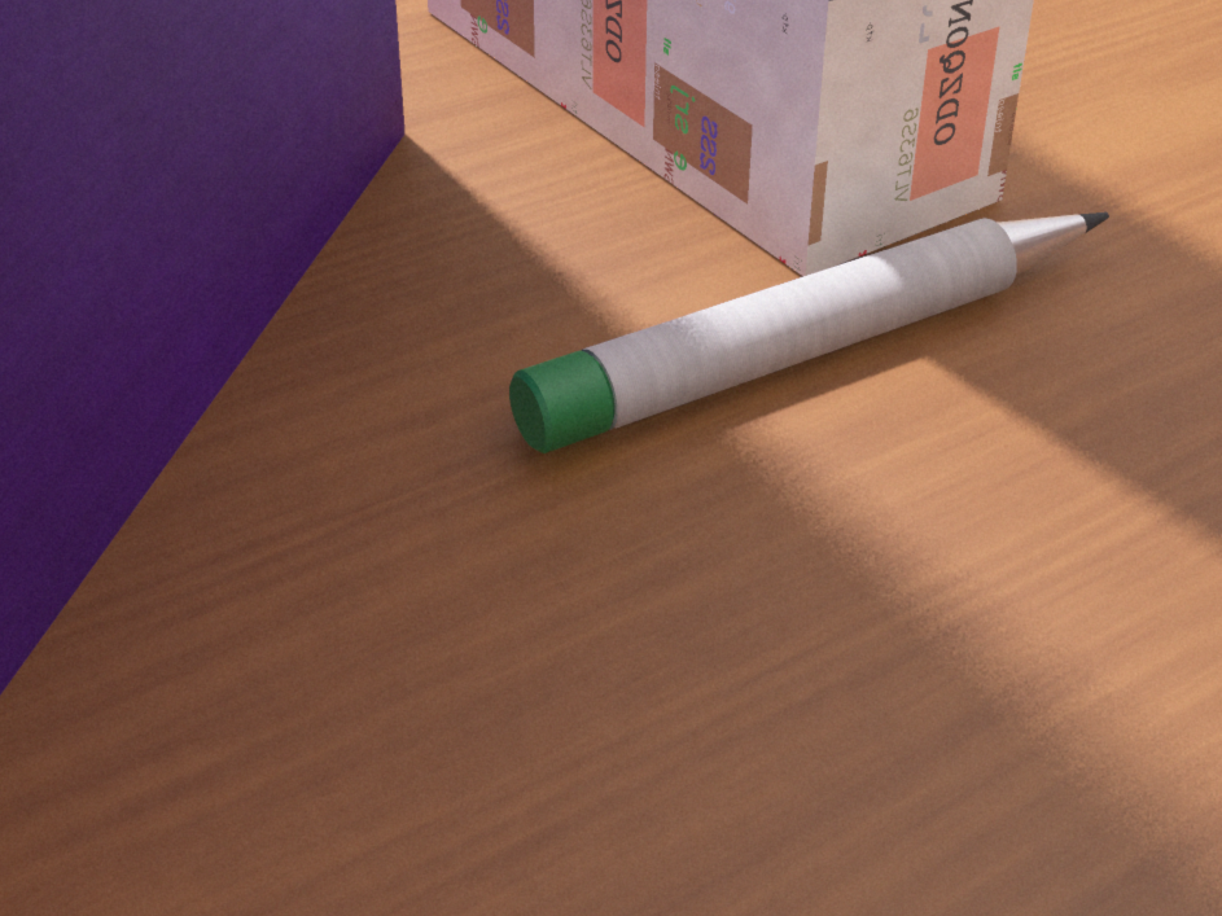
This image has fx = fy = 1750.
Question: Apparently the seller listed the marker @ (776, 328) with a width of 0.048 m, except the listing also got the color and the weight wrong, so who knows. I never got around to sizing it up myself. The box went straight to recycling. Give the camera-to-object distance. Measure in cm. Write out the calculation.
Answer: Actual size ≈ 1.5 cm
Edge pixels: (799, 279), (823, 353)
Apparent size = √((823 − 799)² + (353 − 279)²) = 78 px
Depth = focal length × actual size ÷ apparent size = 1750 × 1.5 ÷ 78 = 33.7 cm
